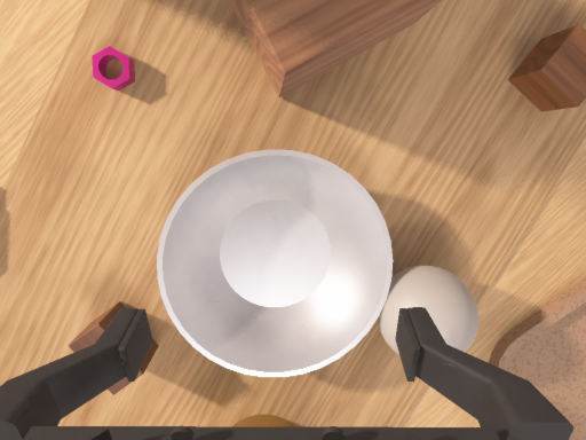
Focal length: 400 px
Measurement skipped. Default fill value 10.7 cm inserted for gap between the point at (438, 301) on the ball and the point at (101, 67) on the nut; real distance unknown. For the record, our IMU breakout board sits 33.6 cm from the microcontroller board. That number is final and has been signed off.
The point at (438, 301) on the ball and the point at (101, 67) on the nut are 22.2 cm apart.
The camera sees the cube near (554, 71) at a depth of 21.5 cm.
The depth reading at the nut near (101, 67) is 22.1 cm.
